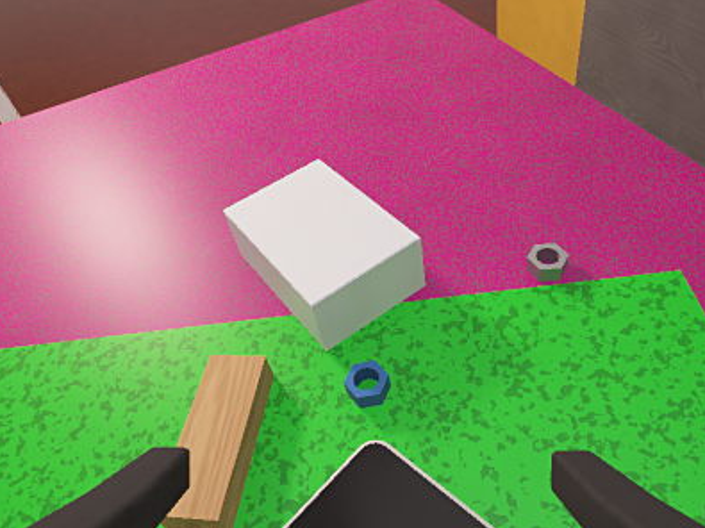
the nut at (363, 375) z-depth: 29 cm
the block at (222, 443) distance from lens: 26 cm
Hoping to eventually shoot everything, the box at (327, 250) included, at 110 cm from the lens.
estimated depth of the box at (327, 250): 31 cm
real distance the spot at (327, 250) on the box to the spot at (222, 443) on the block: 11 cm
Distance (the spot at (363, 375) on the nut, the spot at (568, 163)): 21 cm
